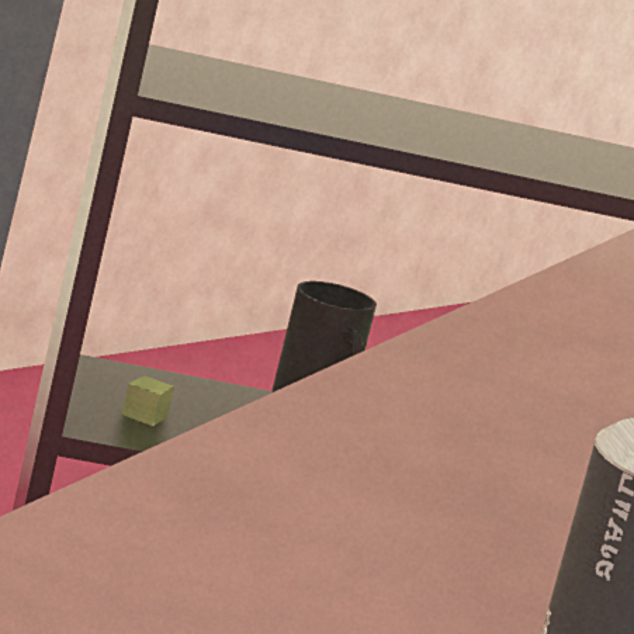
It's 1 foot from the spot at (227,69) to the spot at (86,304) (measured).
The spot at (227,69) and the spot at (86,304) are 1 foot apart.
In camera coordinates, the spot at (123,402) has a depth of 7.9 feet.
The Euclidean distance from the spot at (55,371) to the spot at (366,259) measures 9.9 feet.
